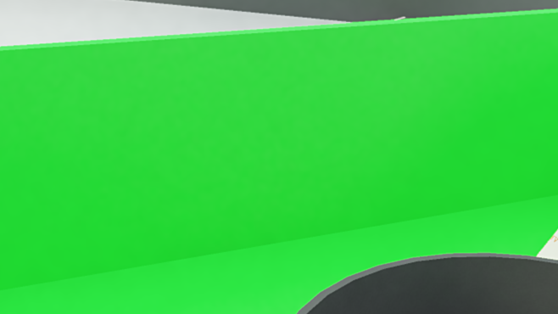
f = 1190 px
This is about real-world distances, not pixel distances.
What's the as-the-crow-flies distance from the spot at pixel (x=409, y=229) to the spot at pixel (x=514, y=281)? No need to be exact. 22 cm
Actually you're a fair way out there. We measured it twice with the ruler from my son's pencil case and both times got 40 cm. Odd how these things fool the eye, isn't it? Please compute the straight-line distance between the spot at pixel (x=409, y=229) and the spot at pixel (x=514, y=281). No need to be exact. 40 cm
